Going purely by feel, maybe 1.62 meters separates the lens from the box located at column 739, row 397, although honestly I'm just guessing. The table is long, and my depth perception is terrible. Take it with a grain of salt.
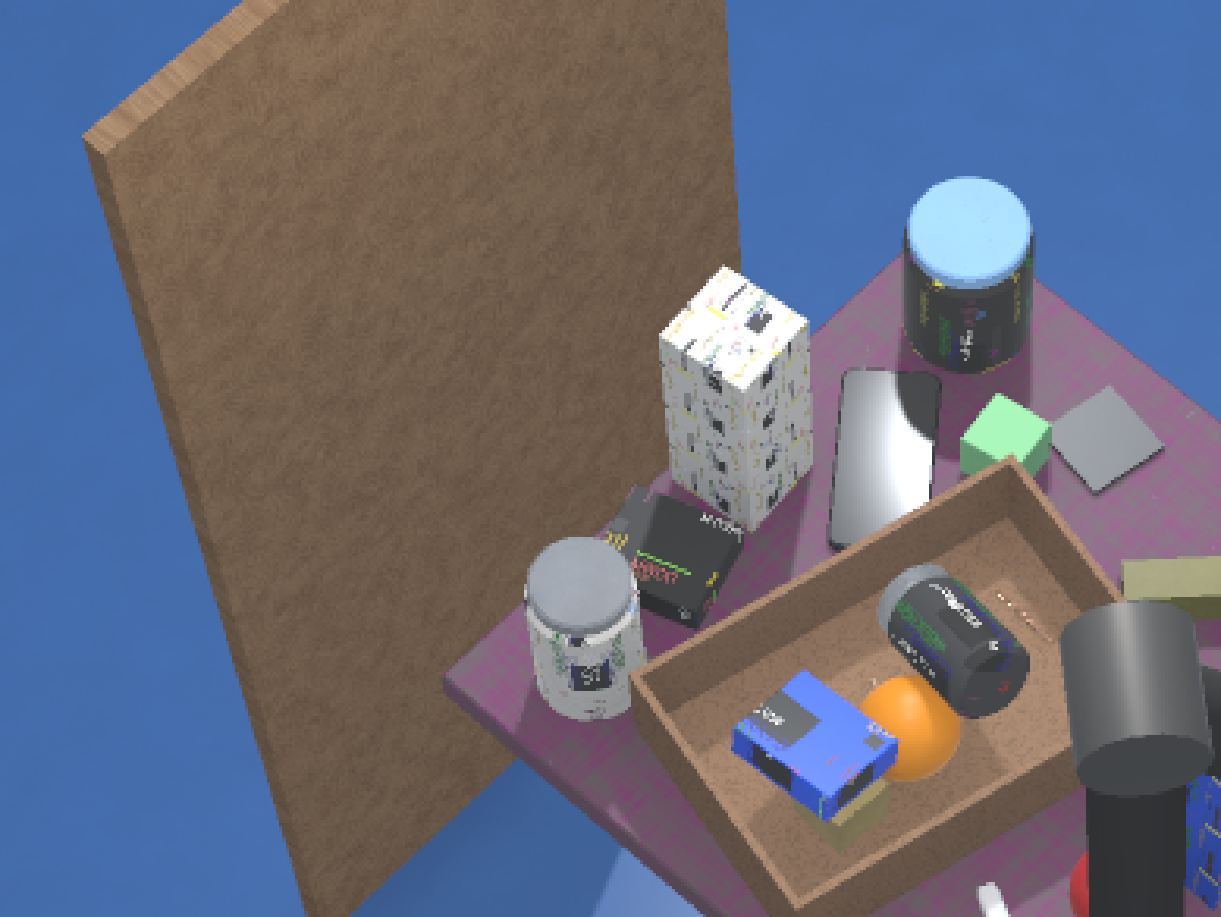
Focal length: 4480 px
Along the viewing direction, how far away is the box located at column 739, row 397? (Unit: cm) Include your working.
Real span ≈ 9.5 cm
Edge pixels: (665, 402), (809, 397)
Span in the image = √((809 - 665)² + (402 - 397)²) = 144 px
Depth = focal length × real span / span in the image = 4480 × 9.5 / 144 = 295.6 cm
